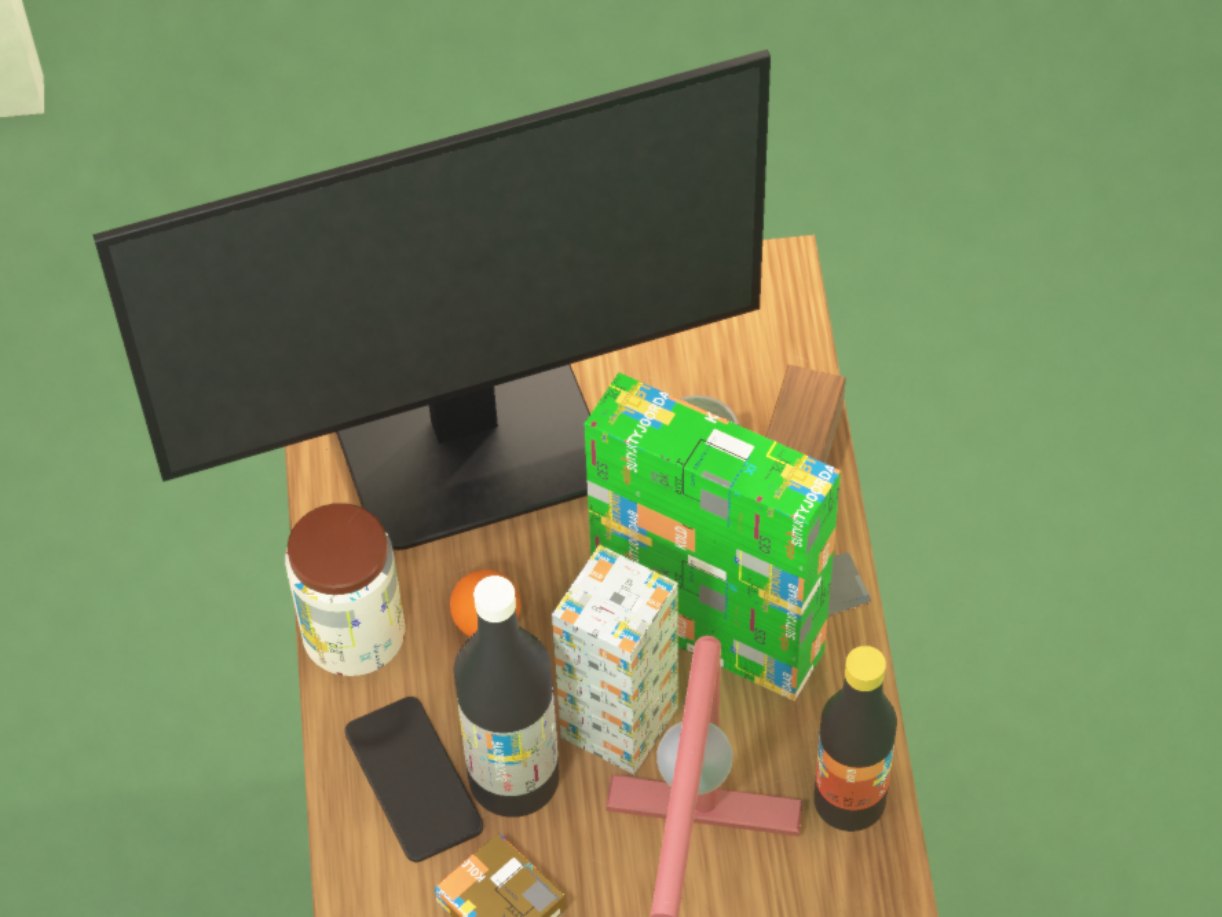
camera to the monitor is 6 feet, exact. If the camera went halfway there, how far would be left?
That would be 3 feet.
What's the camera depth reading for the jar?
In camera coordinates, the jar has a depth of 5.9 feet.
